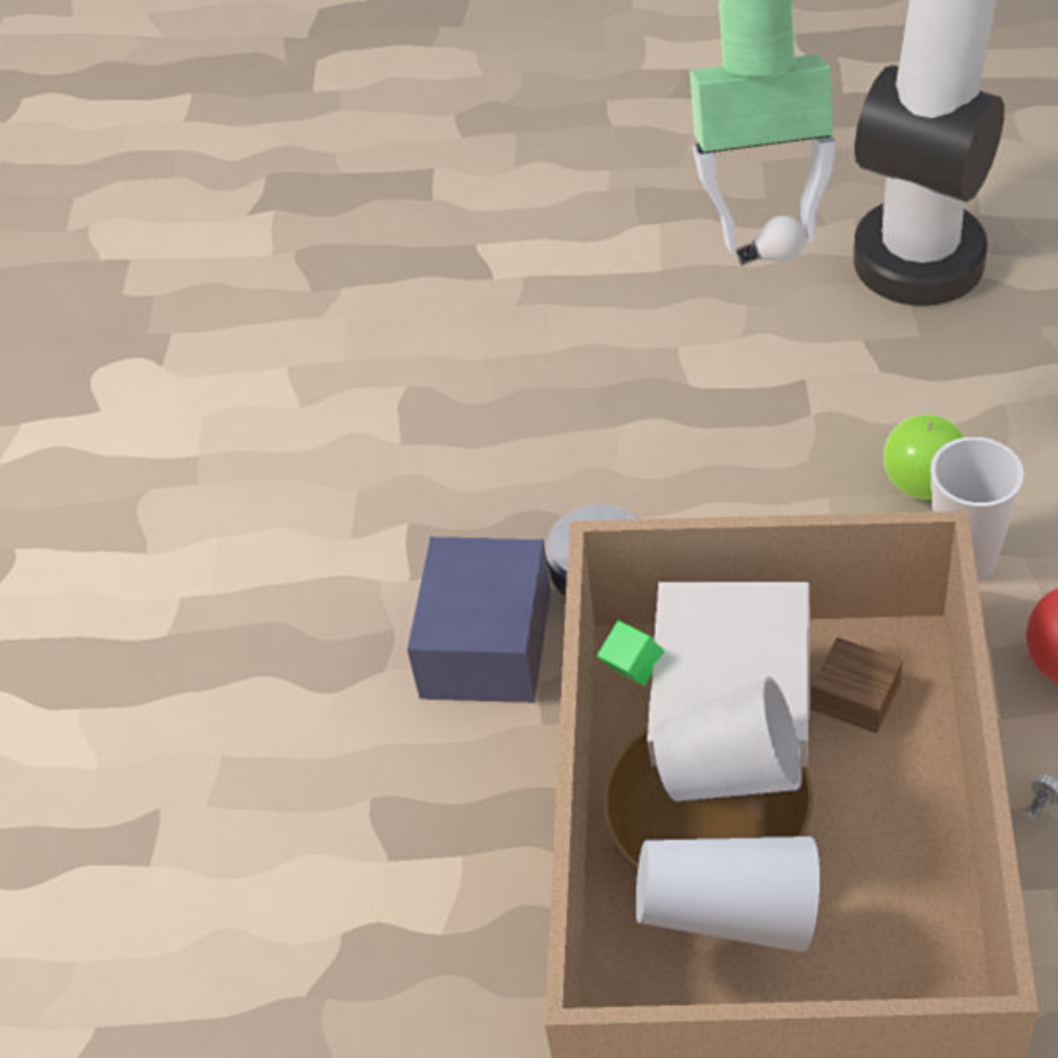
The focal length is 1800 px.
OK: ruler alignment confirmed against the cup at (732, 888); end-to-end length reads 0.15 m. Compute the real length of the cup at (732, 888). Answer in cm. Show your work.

Actual size ≈ 15.0 cm (from the question)
No estimate is needed, so the answer is 15.0 cm.
